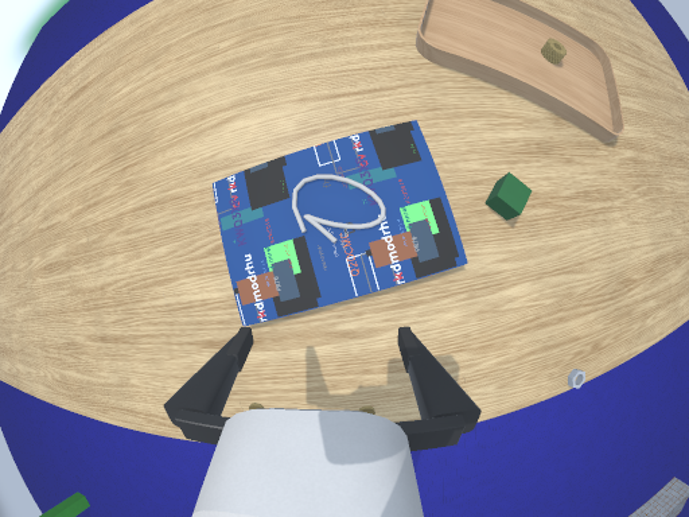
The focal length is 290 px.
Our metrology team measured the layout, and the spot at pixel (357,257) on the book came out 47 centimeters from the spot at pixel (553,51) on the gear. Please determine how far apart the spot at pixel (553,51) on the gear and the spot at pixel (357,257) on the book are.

47 centimeters

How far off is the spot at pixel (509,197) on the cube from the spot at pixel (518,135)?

12 centimeters

